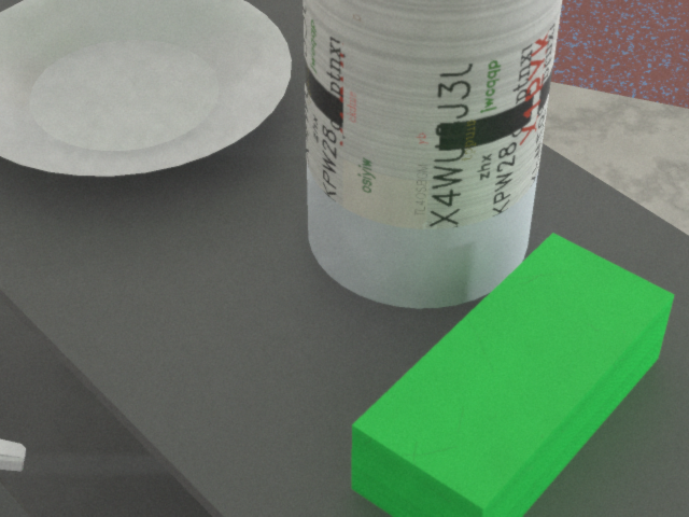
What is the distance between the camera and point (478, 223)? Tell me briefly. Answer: Looks like 45.6 cm.
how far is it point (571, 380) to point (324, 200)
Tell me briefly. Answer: About 11.6 cm.
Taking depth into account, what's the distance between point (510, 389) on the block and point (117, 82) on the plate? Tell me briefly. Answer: It comes to 25.8 cm.
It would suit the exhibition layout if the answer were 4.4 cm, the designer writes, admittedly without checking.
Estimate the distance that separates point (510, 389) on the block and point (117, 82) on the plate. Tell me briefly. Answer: Roughly 25.8 cm.
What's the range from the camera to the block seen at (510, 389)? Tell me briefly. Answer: Approximately 40.8 cm.
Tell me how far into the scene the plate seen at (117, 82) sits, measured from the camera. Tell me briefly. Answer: I'd estimate 57.6 cm.
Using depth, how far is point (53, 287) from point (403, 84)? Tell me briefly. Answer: Somewhere around 16.4 cm.
